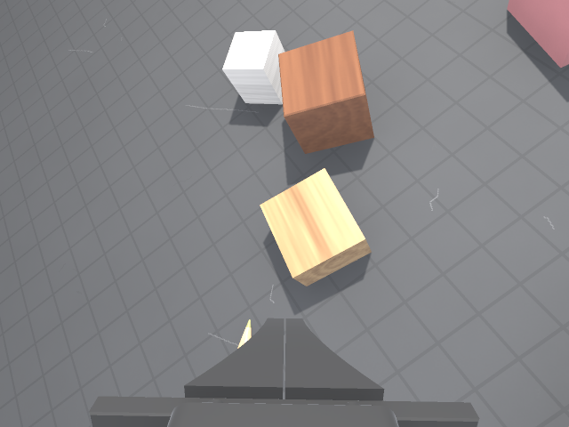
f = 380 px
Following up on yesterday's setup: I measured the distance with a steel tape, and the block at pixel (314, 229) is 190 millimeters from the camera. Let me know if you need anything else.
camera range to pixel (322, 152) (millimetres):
233
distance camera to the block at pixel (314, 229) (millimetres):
190
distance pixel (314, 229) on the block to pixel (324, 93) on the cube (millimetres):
70
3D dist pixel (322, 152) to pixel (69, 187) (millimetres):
201
